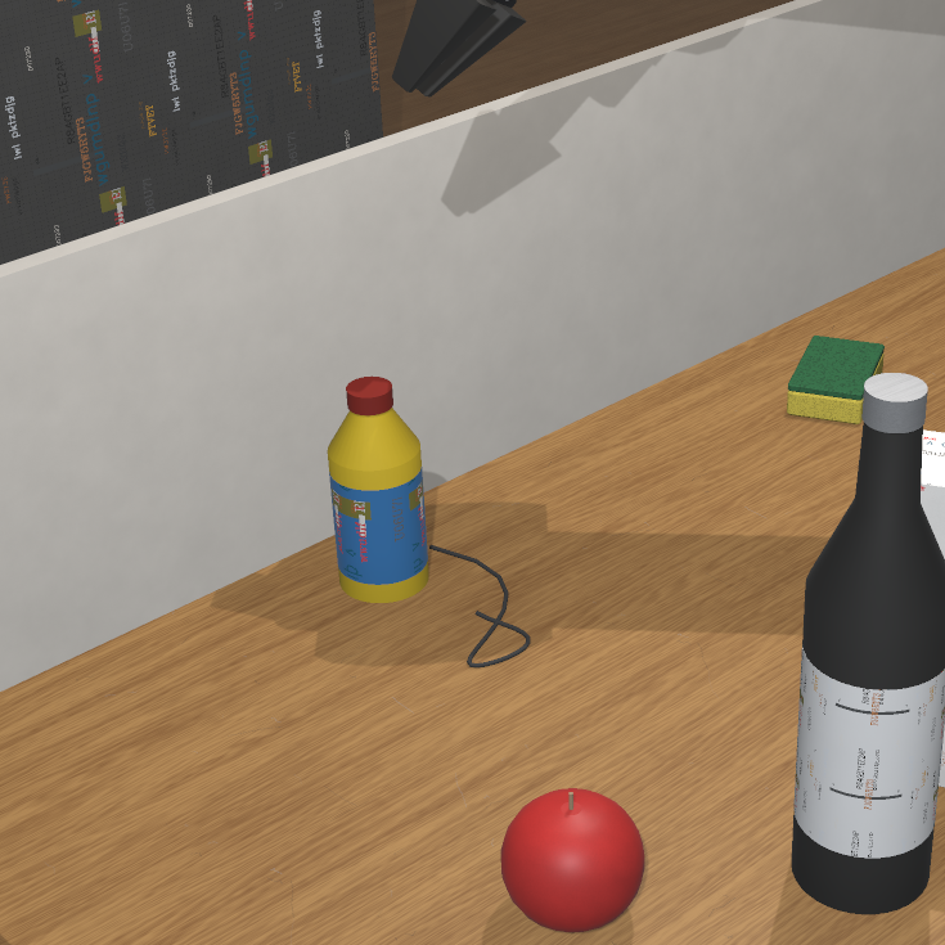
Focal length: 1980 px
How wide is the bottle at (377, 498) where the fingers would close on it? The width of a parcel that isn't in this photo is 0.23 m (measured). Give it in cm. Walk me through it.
Depth ≈ 130.4 cm
Endpoints: (332, 493), (421, 486)
Apparent span = √((421 - 332)² + (493 - 486)²) = 89 px
True span = depth × apparent span / focal length = 130.4 × 89 / 1980 = 5.9 cm
